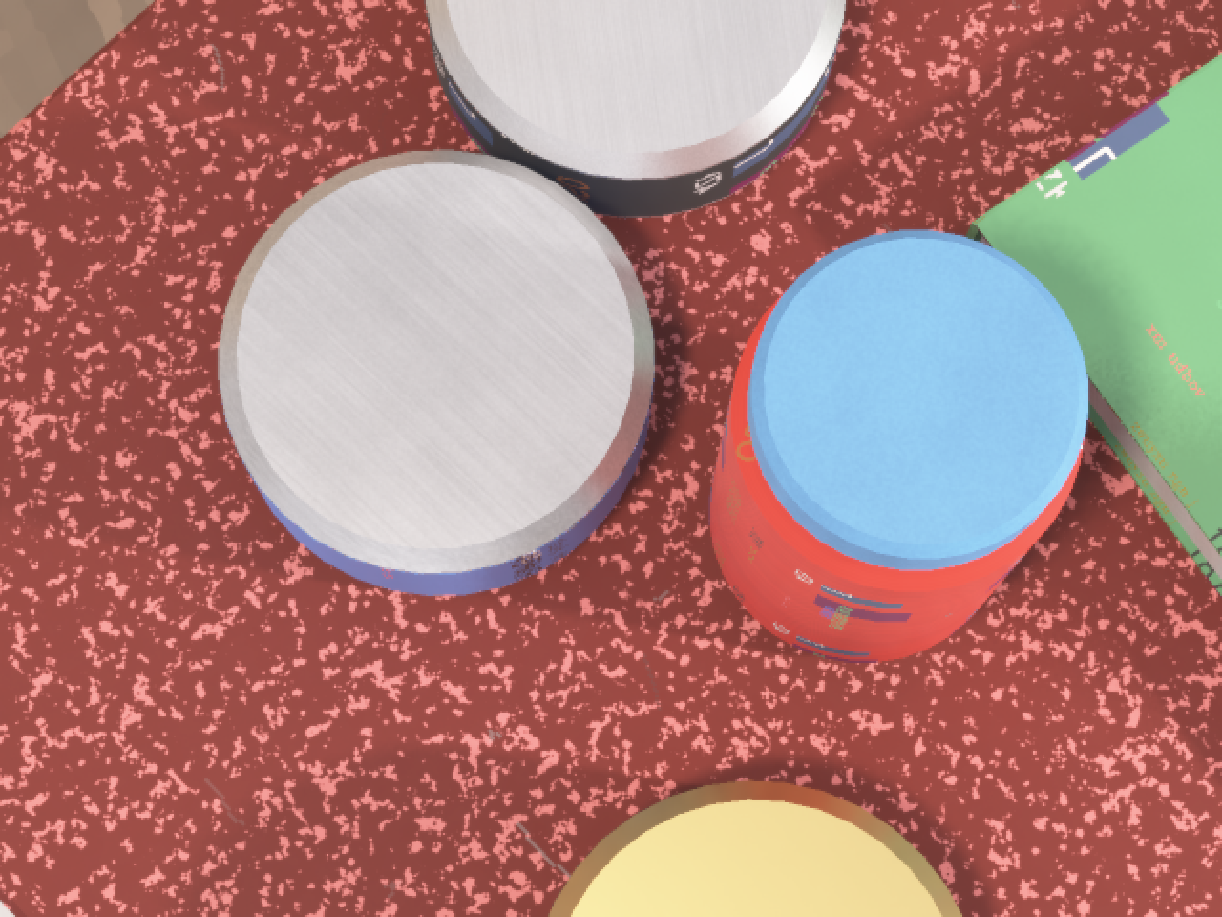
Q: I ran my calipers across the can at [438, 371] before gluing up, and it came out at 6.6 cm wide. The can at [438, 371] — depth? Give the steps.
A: Actual size ≈ 6.6 cm (as stated)
Edges: (220, 373), (653, 373)
Size in the image = 653 − 220 = 433 px
Focal length ≈ 2890 px
Depth = focal length × actual size ÷ size in the image = 2890 × 6.6 ÷ 433 = 44.1 cm
